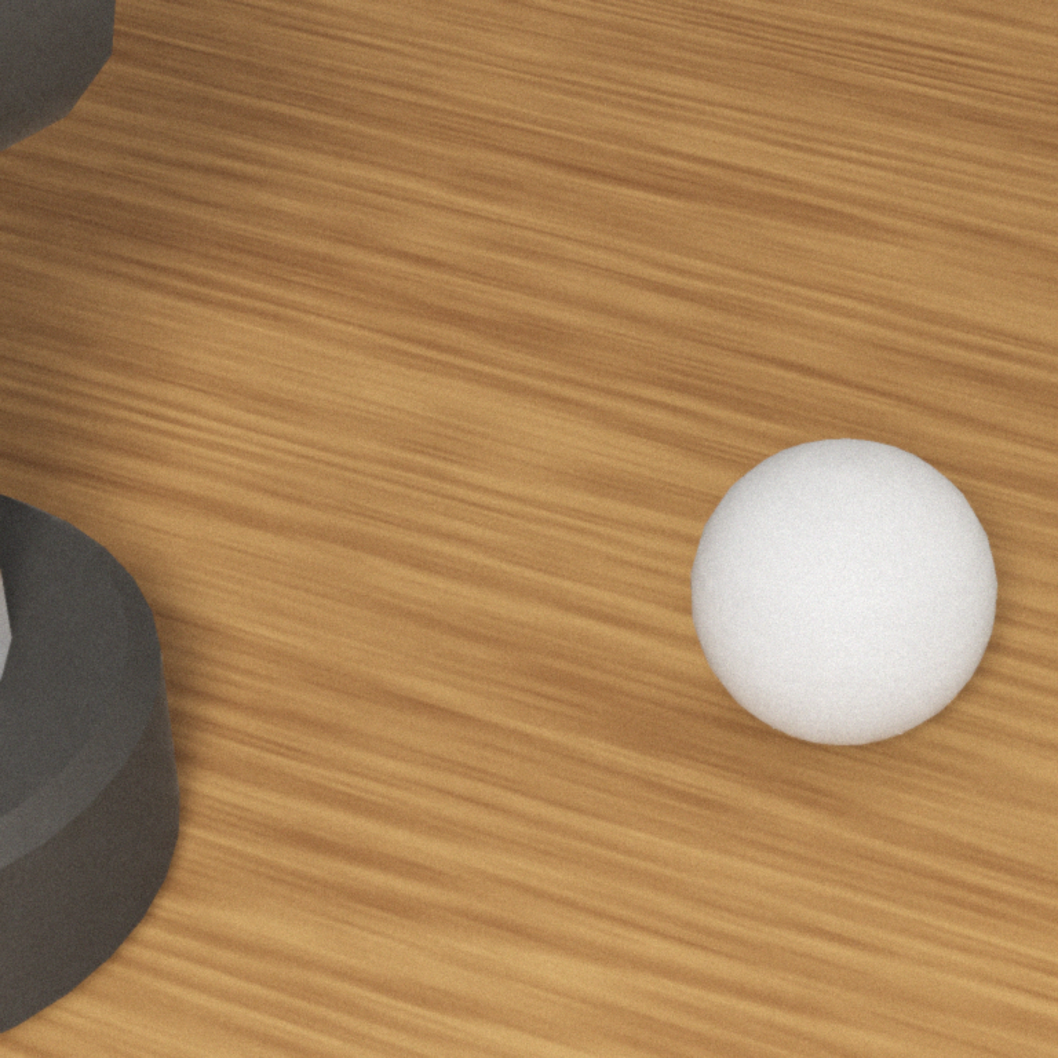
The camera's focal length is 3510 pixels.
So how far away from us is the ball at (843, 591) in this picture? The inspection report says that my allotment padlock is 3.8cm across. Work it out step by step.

Actual size ≈ 4.3 cm
Opposite edges: (692, 592), (996, 592)
Size in pixels = 996 - 692 = 304 px
Depth = focal length · actual size / size in pixels = 3510 · 4.3 / 304 = 49.6 cm
